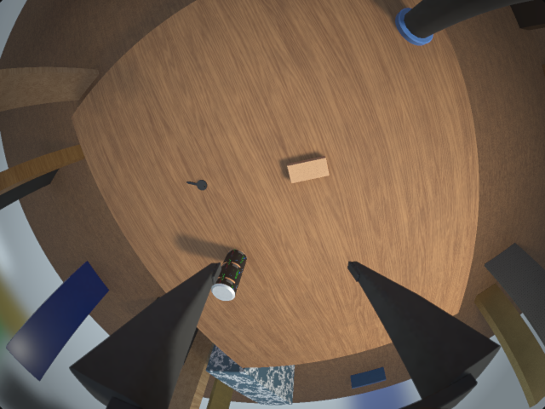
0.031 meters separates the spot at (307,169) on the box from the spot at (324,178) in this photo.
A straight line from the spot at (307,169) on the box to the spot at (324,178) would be 0.031 meters long.
